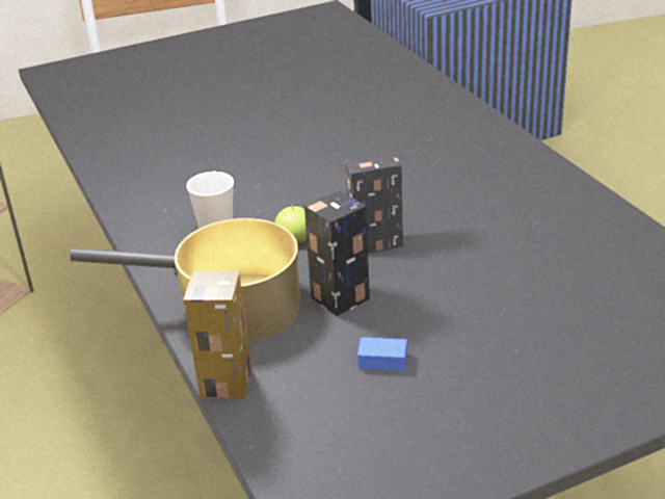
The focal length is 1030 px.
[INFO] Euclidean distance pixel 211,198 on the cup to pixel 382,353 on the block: 0.47 metres
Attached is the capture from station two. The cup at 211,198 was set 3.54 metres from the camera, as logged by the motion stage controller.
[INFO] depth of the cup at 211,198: 3.54 metres
